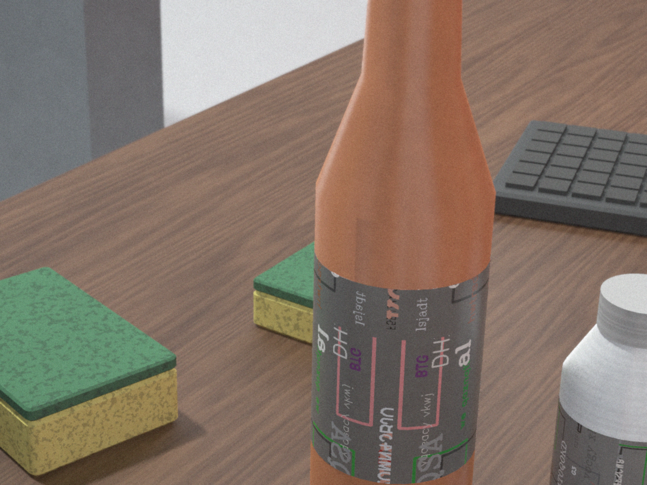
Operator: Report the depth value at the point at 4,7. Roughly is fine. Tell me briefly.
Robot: Estimated at 224 centimetres.
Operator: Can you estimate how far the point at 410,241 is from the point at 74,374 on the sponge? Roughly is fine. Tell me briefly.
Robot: ~18 centimetres
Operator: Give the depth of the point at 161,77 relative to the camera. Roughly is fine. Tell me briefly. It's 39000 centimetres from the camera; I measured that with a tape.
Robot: Roughly 236 centimetres. The 39000 centimetres figure must have the wrong number or unit.
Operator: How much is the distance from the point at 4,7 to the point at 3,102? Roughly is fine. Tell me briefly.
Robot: Around 17 centimetres.
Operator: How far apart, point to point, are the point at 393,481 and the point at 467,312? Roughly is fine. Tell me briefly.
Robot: Looks like 7 centimetres.
